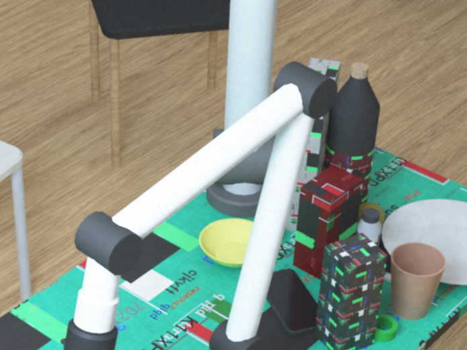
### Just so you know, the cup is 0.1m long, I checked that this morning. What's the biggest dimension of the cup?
0.1m

